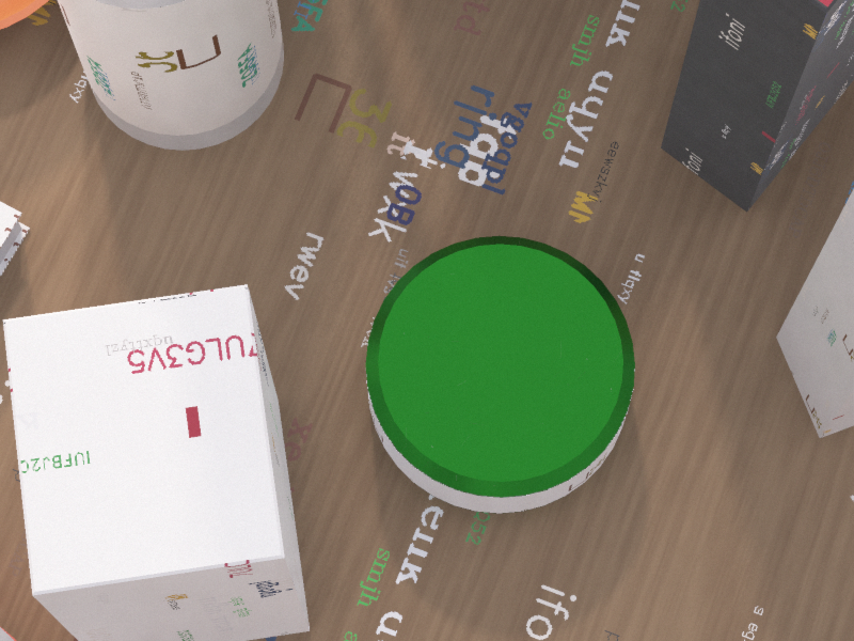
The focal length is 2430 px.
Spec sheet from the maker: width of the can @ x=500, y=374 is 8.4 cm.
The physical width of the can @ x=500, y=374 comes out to 8.4 cm.
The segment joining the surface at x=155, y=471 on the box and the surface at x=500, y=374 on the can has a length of 14.8 cm.
